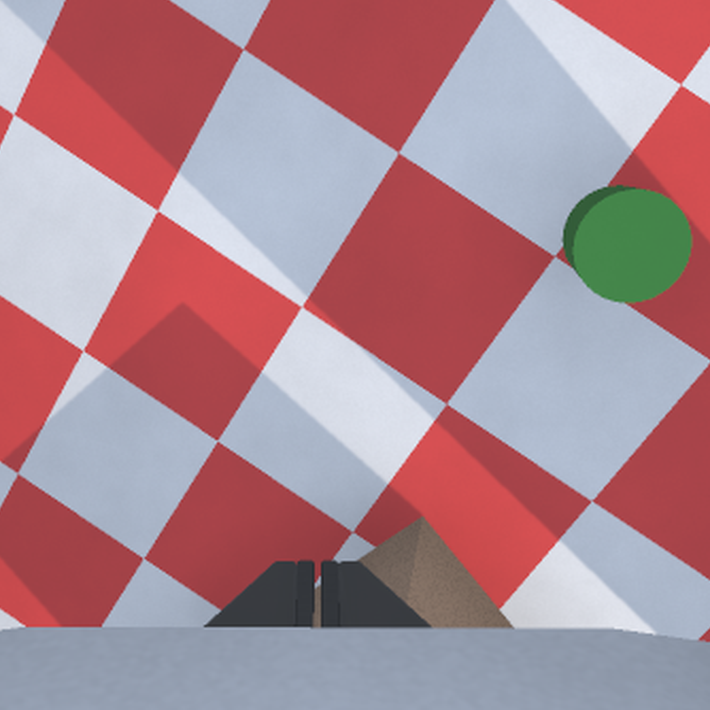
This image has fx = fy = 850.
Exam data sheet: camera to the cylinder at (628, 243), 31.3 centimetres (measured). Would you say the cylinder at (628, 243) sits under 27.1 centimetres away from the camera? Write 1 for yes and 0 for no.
0
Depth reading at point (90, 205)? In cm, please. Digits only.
38.7
